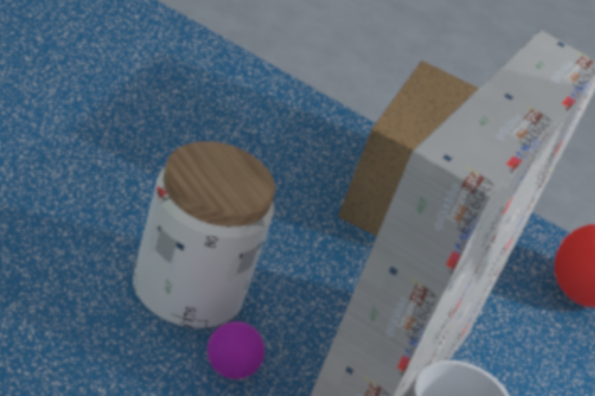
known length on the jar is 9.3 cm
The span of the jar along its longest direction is 9.3 cm.
